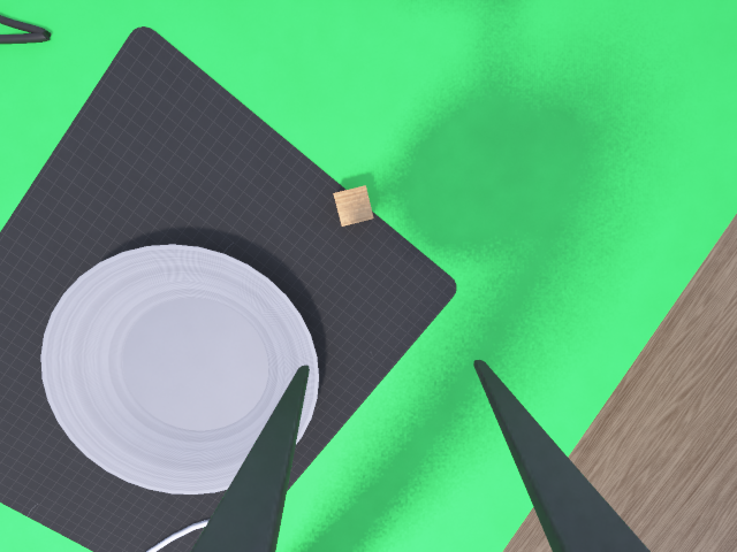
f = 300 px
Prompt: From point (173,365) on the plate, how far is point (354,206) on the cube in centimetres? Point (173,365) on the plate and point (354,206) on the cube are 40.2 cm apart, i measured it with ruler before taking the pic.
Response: 40.2 cm

